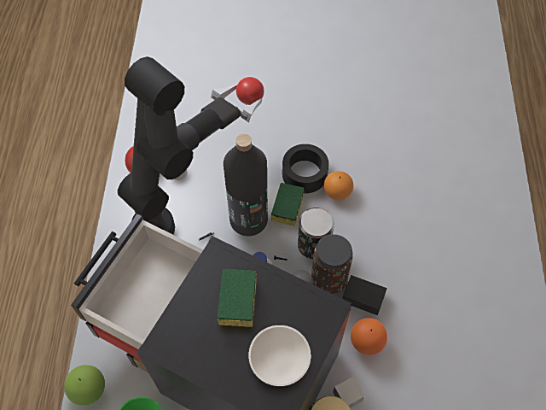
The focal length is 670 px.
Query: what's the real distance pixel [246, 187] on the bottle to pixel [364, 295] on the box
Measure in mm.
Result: Looks like 341 mm.
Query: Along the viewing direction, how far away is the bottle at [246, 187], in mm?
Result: About 1323 mm from the camera.
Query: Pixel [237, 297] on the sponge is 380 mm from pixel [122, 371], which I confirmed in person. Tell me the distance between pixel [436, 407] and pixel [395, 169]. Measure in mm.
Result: It comes to 544 mm.
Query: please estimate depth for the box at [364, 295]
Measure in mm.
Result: That's 1359 mm.
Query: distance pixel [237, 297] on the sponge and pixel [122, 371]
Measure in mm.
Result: 380 mm
